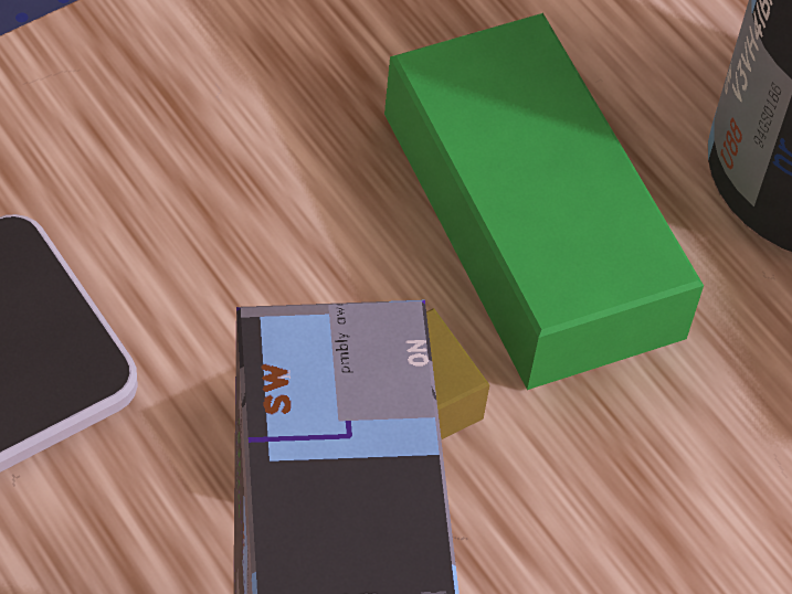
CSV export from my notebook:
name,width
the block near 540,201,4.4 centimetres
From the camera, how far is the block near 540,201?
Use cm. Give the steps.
True span = 4.4 cm (given)
Endpoints: (451, 243), (625, 152)
Apparent span = sqrt((625 - 451)**2 + (243 - 152)**2) = 196 px
Focal length ~ 2220 px
Distance from the camera = focal length * true span / apparent span = 2220 * 4.4 / 196 = 49.8 cm
